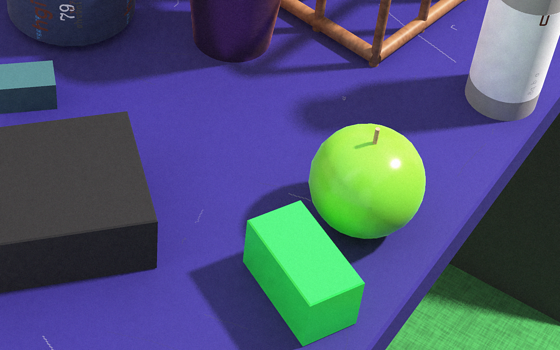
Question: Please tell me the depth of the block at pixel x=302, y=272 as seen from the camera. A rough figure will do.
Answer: around 58 cm

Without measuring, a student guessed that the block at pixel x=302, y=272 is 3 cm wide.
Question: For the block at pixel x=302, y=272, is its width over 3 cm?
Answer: yes

